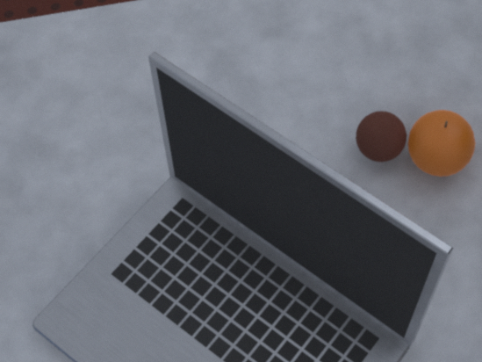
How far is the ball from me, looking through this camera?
86.4 centimeters
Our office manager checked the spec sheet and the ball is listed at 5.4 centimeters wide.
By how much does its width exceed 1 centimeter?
4.4 centimeters
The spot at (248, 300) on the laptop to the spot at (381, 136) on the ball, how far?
22.2 centimeters
